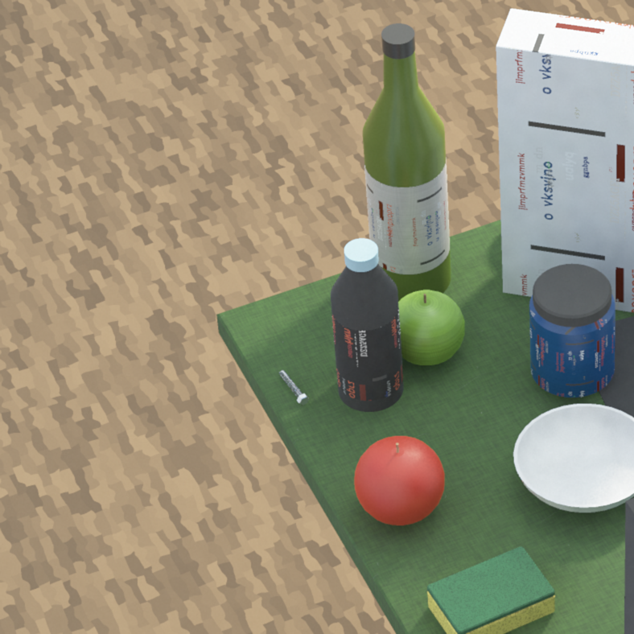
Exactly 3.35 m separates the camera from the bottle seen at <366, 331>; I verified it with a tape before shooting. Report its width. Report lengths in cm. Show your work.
Depth = 335.0 cm (given)
Endpoints: (333, 327), (399, 323)
Apparent span = √((399 - 333)² + (327 - 323)²) = 66 px
Focal length ≈ 3070 px
True span = depth × apparent span / focal length = 335.0 × 66 / 3070 = 7.2 cm
